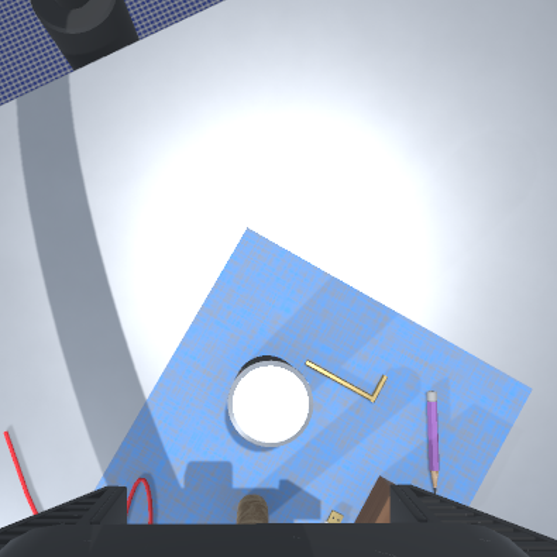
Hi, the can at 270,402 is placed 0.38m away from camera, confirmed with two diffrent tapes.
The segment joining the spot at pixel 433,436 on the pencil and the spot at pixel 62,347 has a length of 0.375m.
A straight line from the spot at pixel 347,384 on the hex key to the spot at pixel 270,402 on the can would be 0.14m long.
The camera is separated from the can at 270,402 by 0.38m.
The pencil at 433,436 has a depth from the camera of 0.493m.
